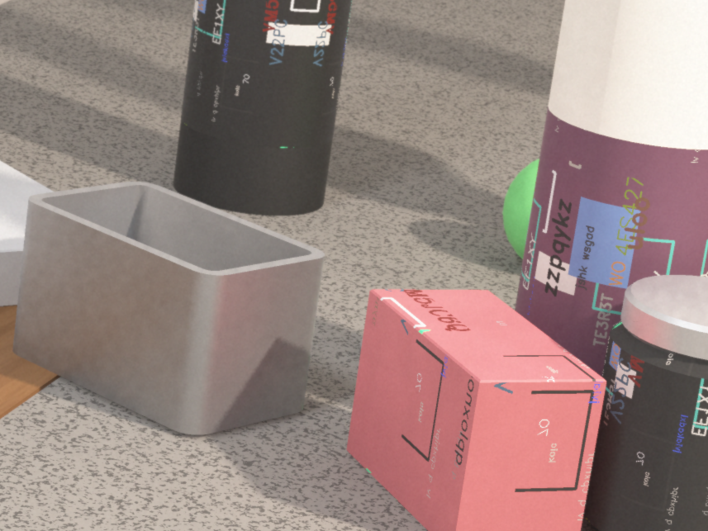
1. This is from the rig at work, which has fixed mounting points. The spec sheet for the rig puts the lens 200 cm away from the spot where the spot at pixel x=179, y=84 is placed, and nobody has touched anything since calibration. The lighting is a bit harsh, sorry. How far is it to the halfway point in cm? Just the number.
100
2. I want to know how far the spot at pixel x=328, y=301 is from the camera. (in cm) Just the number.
154.4
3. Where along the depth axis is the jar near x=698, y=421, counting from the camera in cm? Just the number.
120.8
